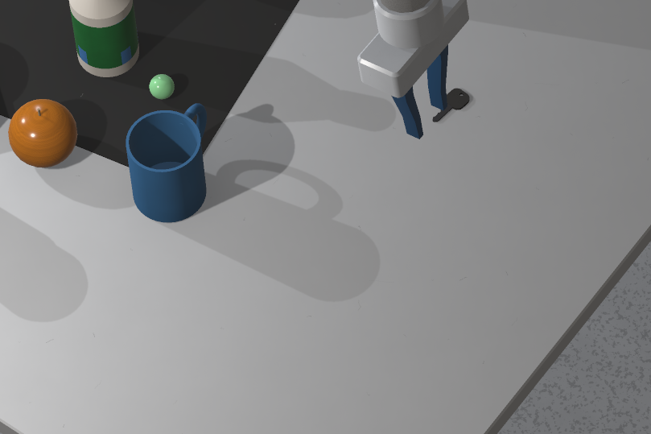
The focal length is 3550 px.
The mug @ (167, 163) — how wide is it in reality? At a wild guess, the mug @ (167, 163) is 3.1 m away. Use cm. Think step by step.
Distance ≈ 350.9 cm
Edges: (129, 163), (203, 163)
Span in the image = 203 - 129 = 74 px
Real span = distance * span in the image / focal length = 350.9 * 74 / 3550 = 7.3 cm
